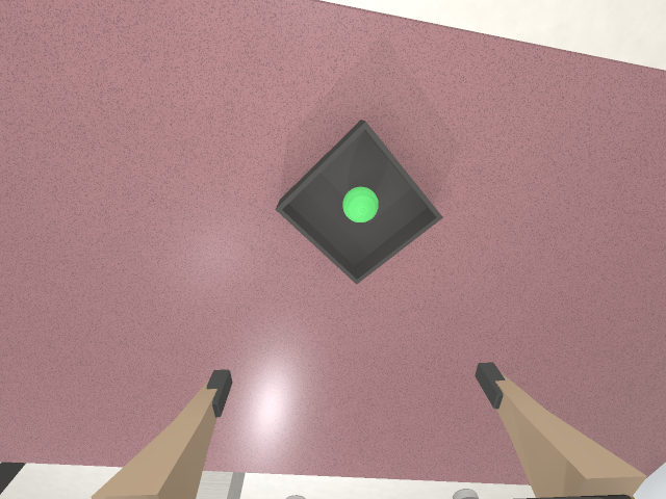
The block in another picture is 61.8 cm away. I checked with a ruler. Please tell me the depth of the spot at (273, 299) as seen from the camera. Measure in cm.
about 40.6 cm
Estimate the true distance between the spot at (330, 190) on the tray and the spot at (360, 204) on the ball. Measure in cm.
about 5 cm
